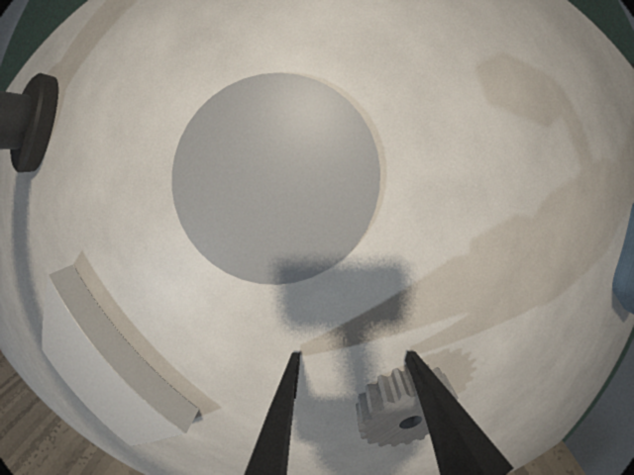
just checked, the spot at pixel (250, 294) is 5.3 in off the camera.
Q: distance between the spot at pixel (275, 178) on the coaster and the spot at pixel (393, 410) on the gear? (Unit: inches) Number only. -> 6.2
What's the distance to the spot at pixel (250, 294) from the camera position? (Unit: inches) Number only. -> 5.3
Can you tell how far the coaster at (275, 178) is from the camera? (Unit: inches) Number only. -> 4.5
